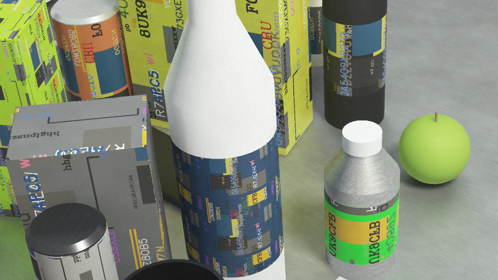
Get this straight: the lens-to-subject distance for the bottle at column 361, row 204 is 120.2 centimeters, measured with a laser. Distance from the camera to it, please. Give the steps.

Depth ≈ 120.2 cm (given)
Answer: 120.2 cm
